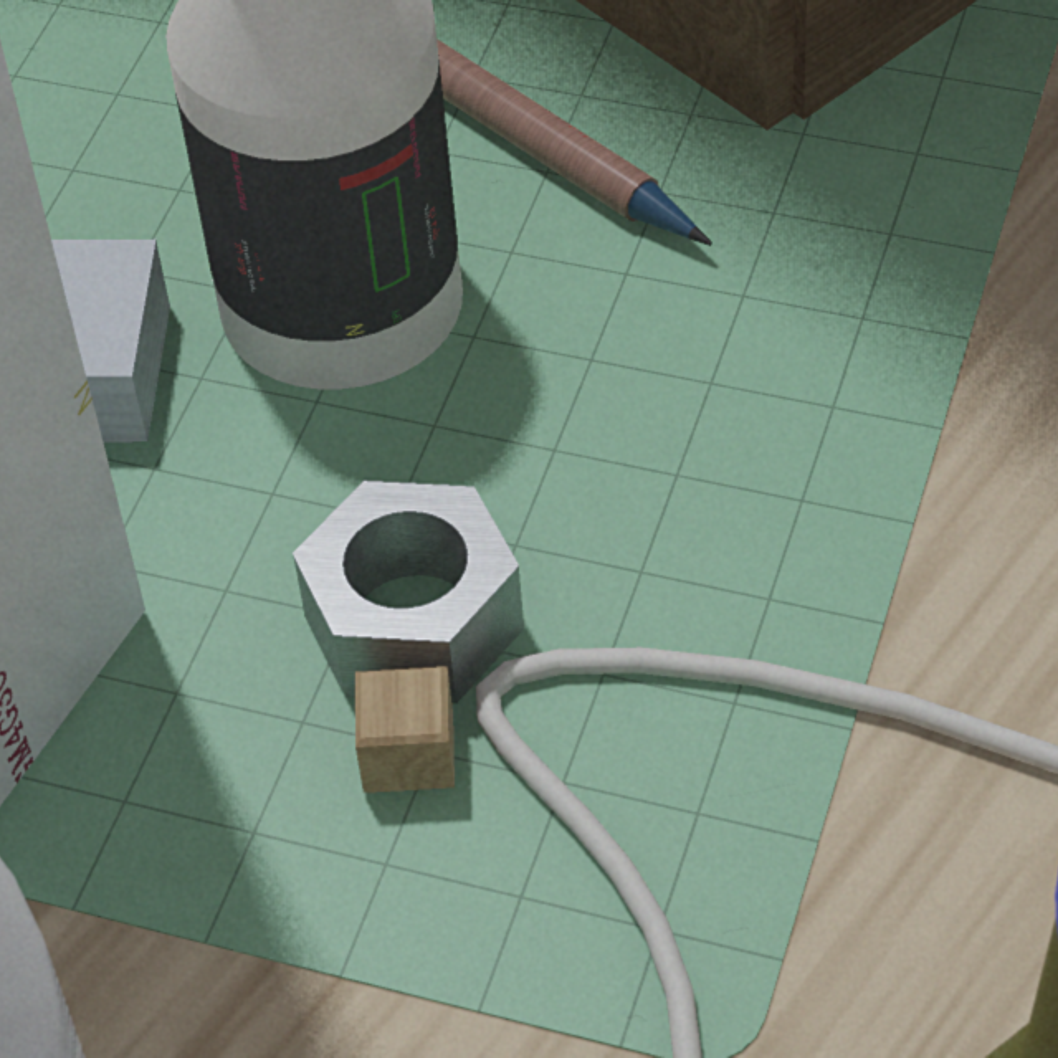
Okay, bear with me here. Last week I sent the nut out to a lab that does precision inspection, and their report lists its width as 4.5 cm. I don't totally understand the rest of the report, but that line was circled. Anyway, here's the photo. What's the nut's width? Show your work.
Physical size: about 4.5 cm (your figure)
There's nothing to calculate: the width is 4.5 cm.
